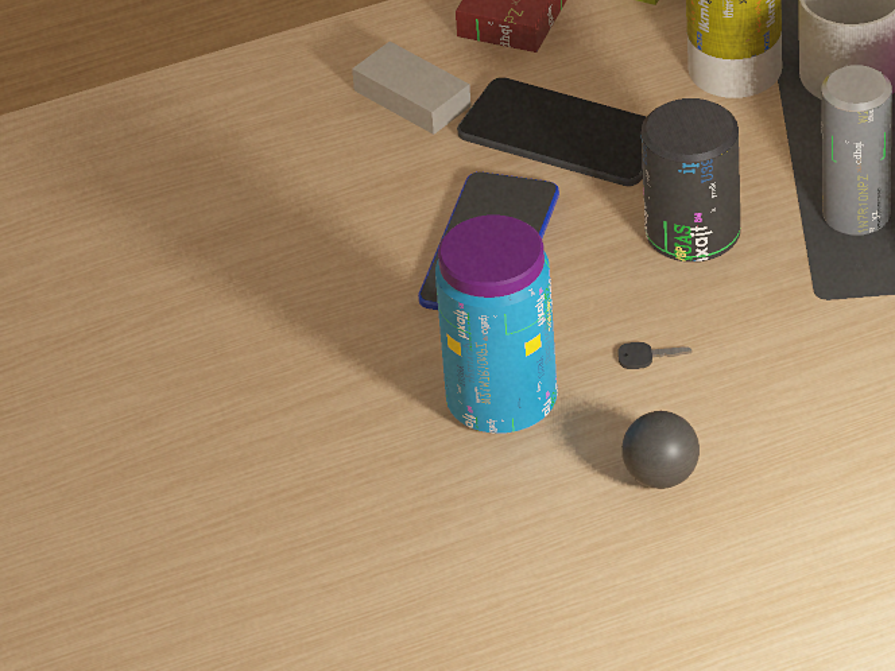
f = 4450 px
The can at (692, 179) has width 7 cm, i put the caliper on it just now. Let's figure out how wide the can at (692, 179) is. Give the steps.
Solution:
Physical span = 7.0 cm (your figure)
So the width is 7.0 cm.
